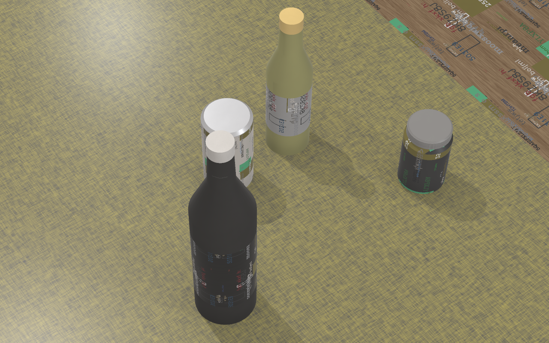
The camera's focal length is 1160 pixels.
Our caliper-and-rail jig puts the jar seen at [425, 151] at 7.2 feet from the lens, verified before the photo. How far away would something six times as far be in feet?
43.2

